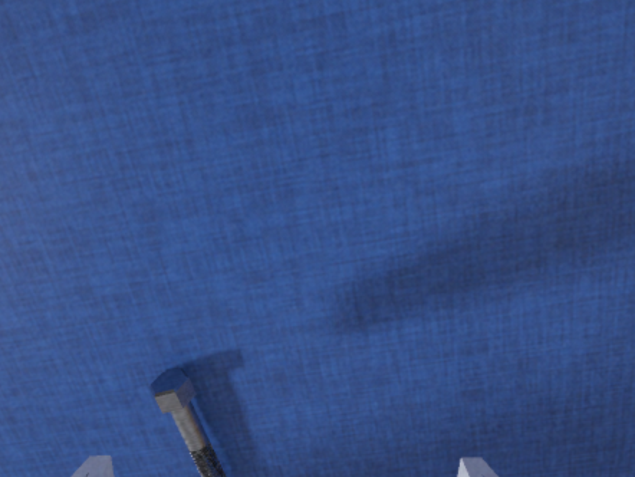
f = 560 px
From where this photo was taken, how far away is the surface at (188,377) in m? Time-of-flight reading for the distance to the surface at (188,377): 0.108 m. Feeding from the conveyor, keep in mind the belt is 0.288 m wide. 0.108 m.
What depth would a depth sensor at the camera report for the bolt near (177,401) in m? 0.101 m.
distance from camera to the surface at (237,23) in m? 0.082 m.
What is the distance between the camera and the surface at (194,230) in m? 0.095 m.
